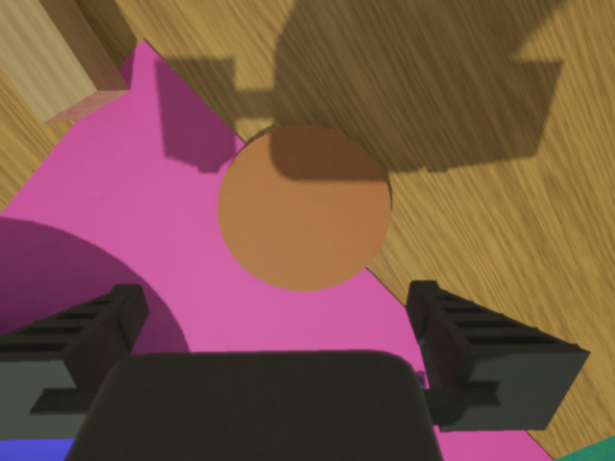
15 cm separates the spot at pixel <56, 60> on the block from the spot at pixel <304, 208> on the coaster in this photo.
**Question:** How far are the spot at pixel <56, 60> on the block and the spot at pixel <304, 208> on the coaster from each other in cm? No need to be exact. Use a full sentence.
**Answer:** A straight line from the spot at pixel <56, 60> on the block to the spot at pixel <304, 208> on the coaster would be 15 cm long.

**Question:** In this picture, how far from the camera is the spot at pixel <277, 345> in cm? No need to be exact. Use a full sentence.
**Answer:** Relative to the camera, the spot at pixel <277, 345> sits at a depth of 28 cm.

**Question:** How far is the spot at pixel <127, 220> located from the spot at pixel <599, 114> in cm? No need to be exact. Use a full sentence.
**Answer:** Between the spot at pixel <127, 220> and the spot at pixel <599, 114>, the distance is 30 cm.

